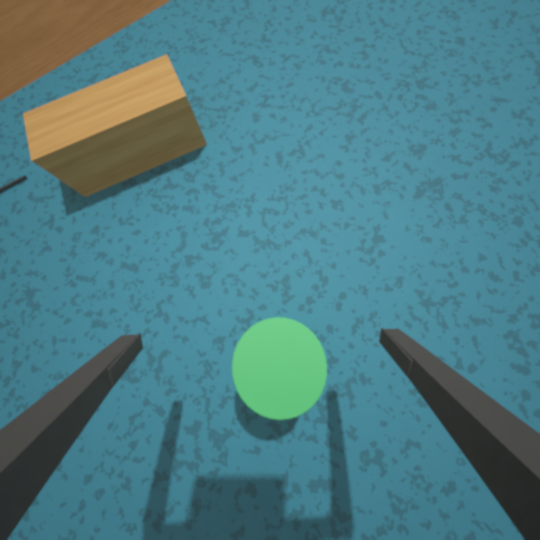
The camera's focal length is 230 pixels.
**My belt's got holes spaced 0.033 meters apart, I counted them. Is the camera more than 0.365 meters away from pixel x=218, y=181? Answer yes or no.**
No

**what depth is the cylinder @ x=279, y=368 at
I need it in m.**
Somewhere near 0.124 meters.

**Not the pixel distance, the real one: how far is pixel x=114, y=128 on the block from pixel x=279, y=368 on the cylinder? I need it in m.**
Roughly 0.236 meters.

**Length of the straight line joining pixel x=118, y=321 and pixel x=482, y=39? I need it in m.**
0.486 meters or so.

